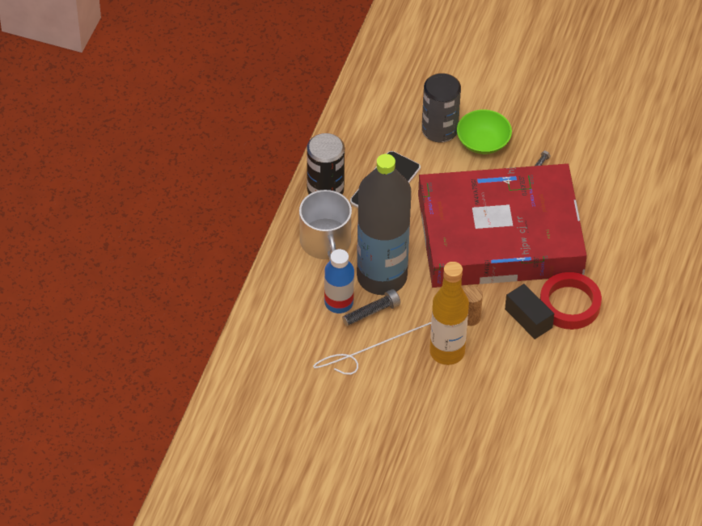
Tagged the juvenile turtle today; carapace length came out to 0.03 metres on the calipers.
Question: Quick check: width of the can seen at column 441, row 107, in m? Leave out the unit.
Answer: 0.06

